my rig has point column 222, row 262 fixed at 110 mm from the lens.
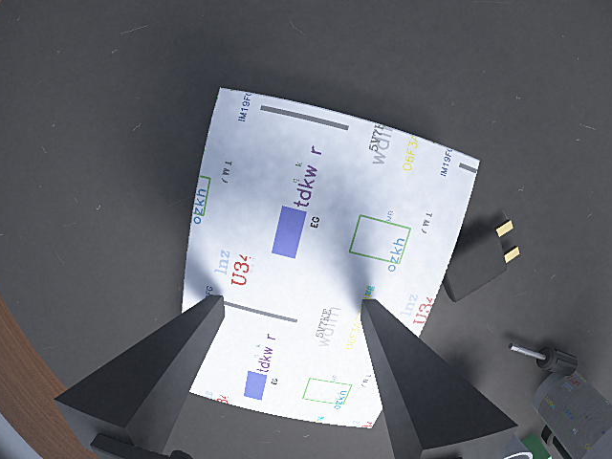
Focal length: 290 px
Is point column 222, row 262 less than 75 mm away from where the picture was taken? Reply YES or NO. NO
